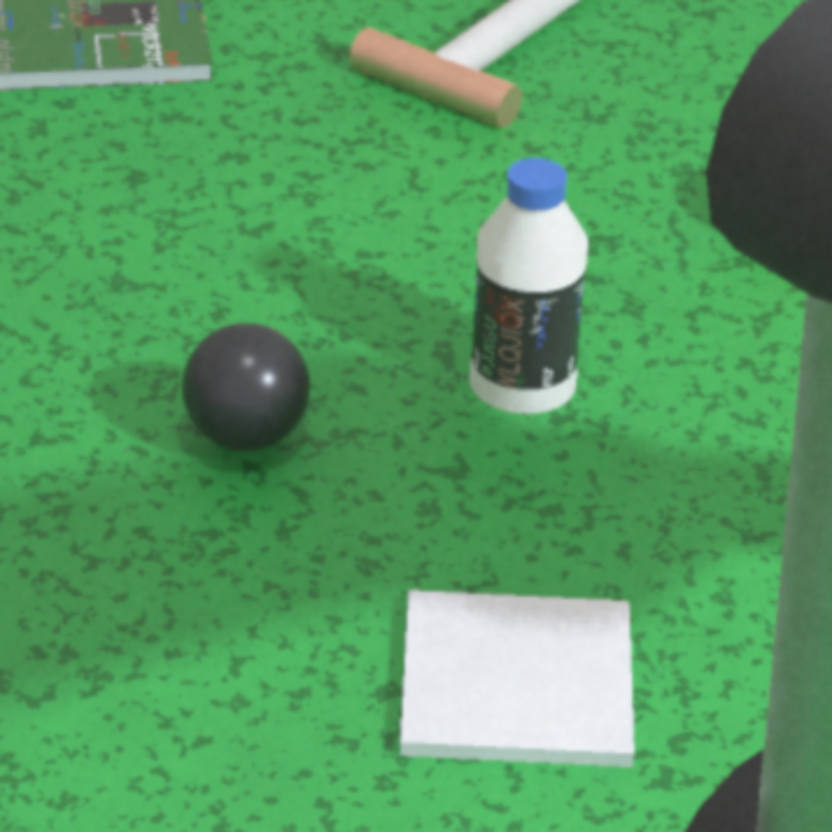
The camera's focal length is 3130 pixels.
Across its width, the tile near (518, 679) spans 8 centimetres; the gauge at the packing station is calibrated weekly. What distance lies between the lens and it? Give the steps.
True size = 8.0 cm (from the question)
Endpoints: (407, 673), (630, 684)
Size in pixels = sqrt((630 - 407)^2 + (684 - 673)^2) = 223 px
Distance from the camera = focal length * true size / size in pixels = 3130 * 8.0 / 223 = 112.3 cm
